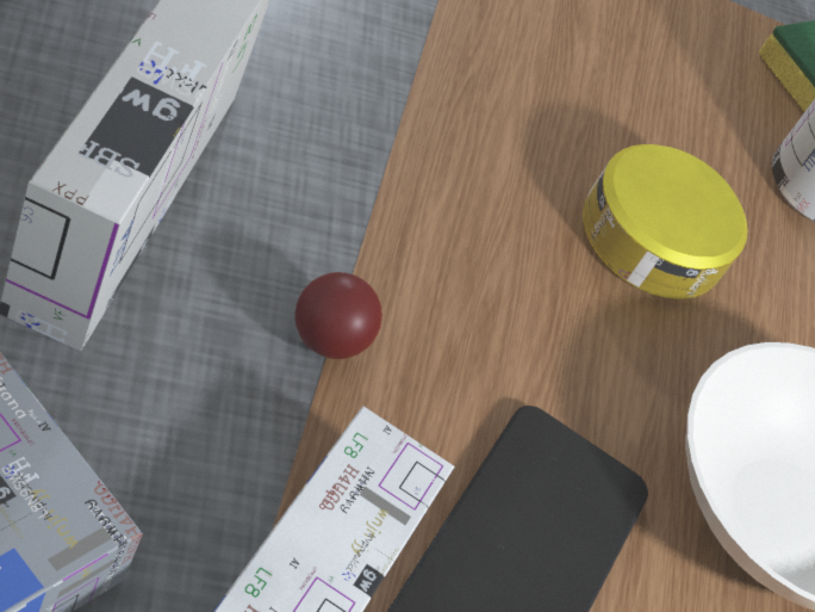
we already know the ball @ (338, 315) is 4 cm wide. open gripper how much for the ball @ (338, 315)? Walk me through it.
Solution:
Actual size: about 4.0 cm (as stated)
No estimate is needed, so the answer is 4.0 cm.
